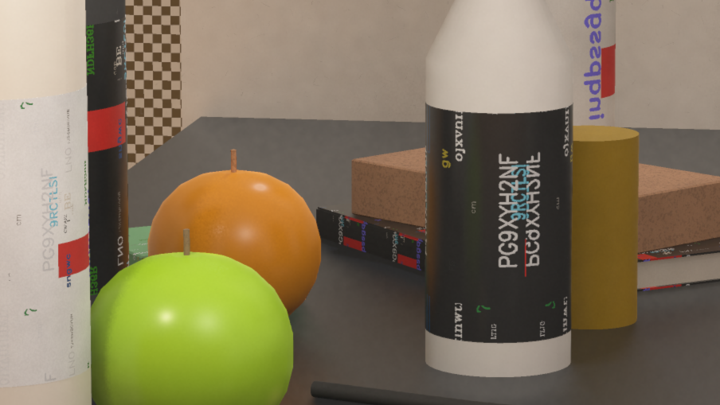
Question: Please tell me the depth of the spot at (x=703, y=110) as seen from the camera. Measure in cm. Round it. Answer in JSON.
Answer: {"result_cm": 227}

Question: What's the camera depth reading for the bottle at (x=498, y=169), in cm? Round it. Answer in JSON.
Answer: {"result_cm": 161}

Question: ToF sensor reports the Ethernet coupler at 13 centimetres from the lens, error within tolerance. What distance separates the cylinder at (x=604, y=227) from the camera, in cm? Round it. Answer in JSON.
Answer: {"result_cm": 171}

